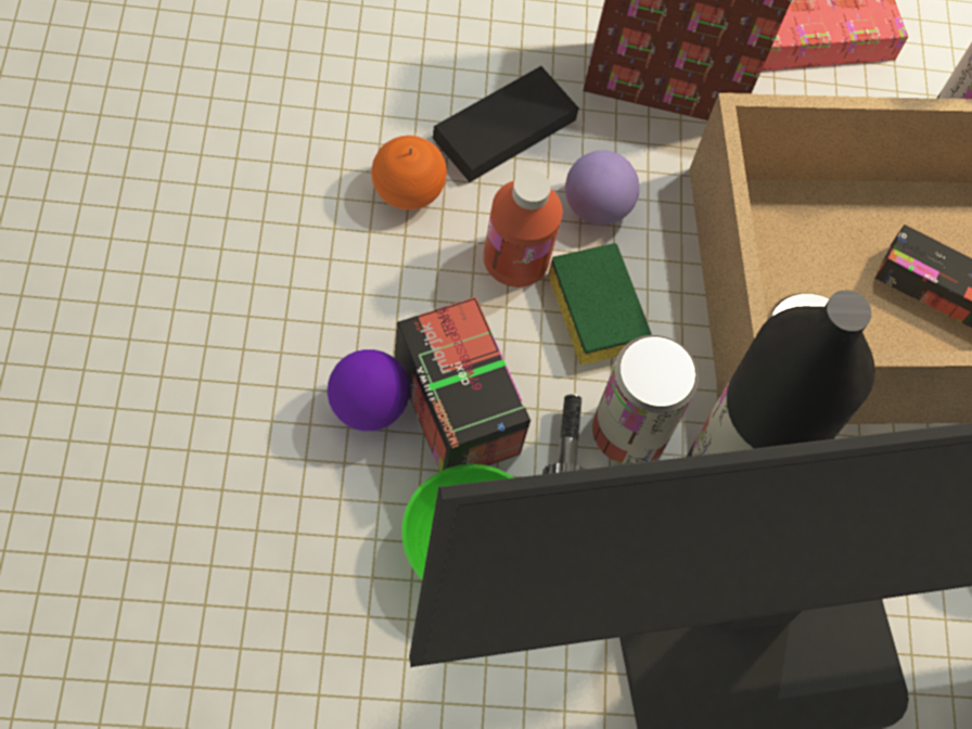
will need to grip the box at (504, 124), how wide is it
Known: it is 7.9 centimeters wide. 7.9 centimeters
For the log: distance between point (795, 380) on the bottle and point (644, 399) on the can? about 19.6 centimeters
